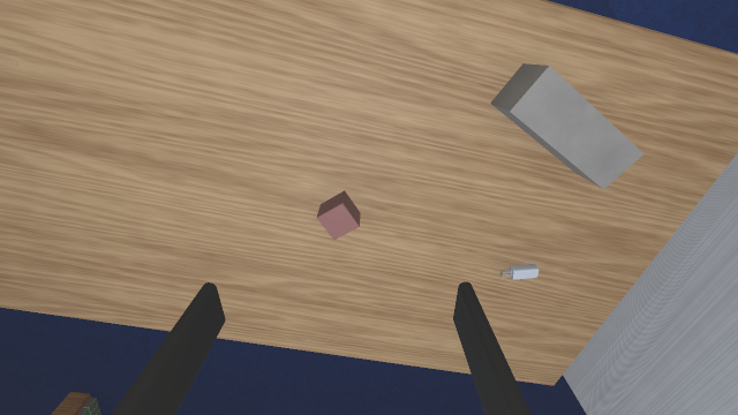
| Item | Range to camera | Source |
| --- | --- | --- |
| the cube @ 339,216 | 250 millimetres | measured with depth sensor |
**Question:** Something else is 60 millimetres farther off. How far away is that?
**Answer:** 310 millimetres

